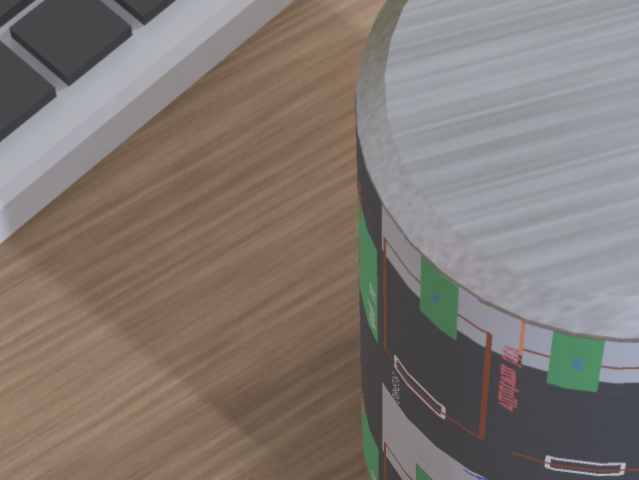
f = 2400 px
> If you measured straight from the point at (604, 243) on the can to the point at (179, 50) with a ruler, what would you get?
15.3 centimetres
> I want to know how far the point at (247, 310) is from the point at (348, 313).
1.8 centimetres
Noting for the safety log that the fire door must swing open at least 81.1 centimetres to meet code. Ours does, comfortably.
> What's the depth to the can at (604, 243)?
31.4 centimetres
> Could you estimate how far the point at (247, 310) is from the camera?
43.6 centimetres
